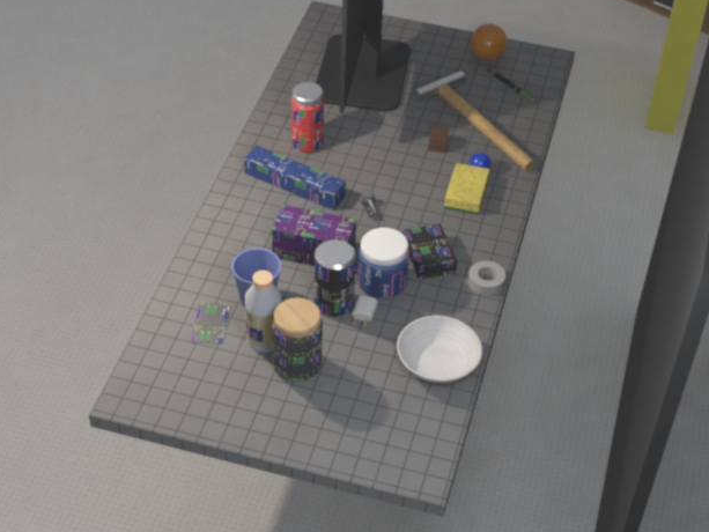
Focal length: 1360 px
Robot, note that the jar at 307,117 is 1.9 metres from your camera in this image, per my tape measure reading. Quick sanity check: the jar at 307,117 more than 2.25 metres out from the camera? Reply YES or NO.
NO

